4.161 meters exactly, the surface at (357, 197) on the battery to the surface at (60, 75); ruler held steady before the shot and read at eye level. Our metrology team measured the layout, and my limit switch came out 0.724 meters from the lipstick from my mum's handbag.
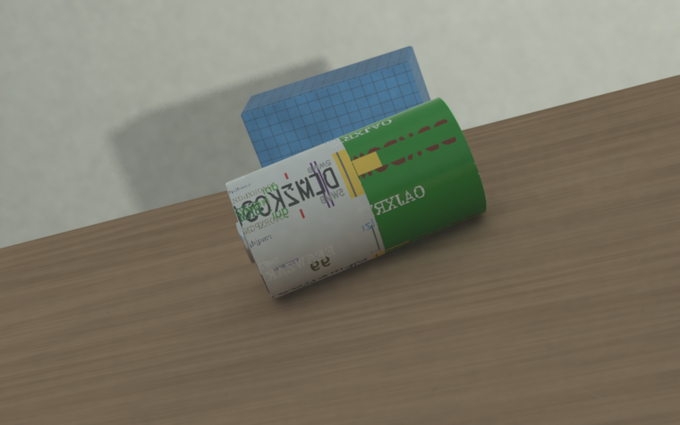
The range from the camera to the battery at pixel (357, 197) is 0.426 meters.
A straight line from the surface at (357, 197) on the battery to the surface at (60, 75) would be 4.161 meters long.
